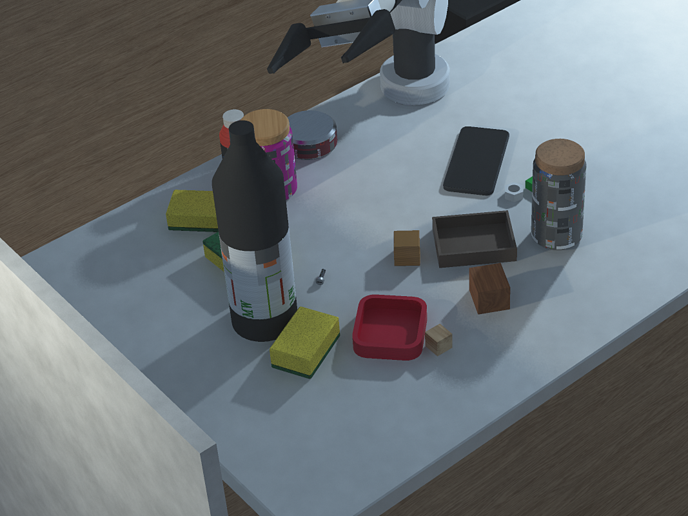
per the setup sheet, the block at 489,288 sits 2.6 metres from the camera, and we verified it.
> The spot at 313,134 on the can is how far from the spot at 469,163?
Straight line: 0.31 metres.
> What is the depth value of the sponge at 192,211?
The camera is 2.82 metres from the sponge at 192,211.
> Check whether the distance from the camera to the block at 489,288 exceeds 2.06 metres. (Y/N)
Y
